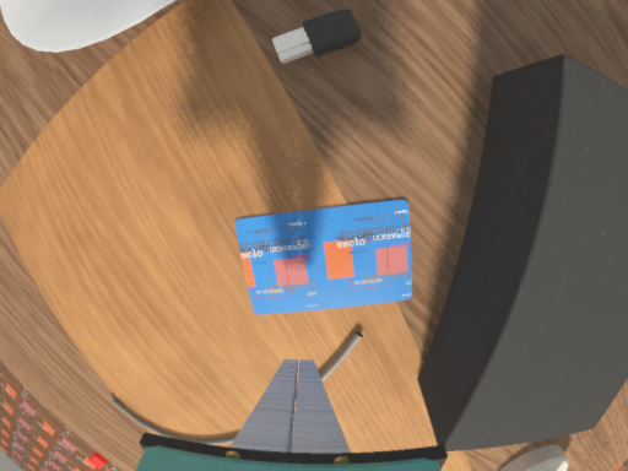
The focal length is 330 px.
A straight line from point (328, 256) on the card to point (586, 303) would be 12 cm long.
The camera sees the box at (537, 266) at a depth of 10 cm.
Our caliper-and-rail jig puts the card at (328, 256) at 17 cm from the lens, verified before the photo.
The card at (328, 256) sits 17 cm from the camera.
